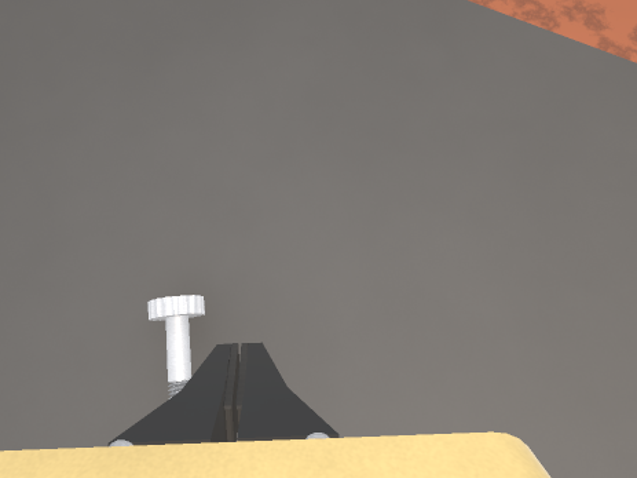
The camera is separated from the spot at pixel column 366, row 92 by 0.18 meters.
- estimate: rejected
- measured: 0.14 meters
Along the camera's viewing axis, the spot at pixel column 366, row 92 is 0.14 meters out.
